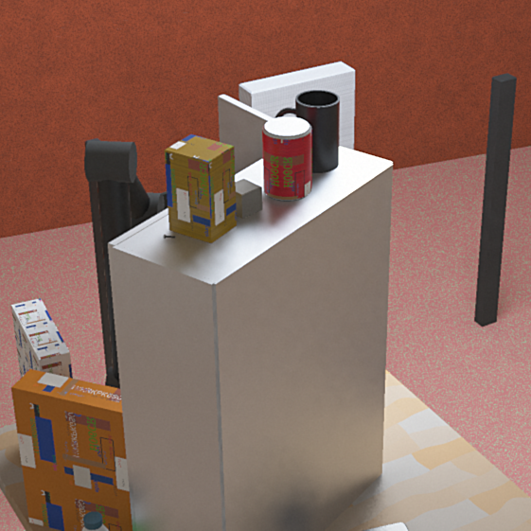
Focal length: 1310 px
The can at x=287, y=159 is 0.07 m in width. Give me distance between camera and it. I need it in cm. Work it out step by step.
Physical span ≈ 7.0 cm (as stated)
Endpoints: (263, 159), (310, 159)
Span in the image = 310 - 263 = 47 px
Depth = focal length · physical span / span in the image = 1310 · 7.0 / 47 = 195.1 cm
